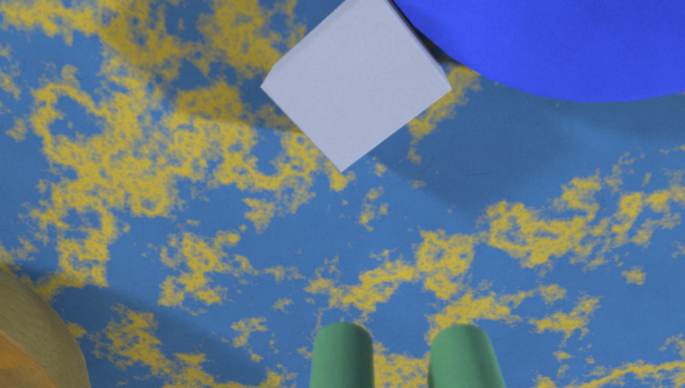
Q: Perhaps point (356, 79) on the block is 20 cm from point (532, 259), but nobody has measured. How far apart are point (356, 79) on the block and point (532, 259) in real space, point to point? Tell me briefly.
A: About 16 cm, straight-line.
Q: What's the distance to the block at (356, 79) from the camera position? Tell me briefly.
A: 21 cm, roughly.
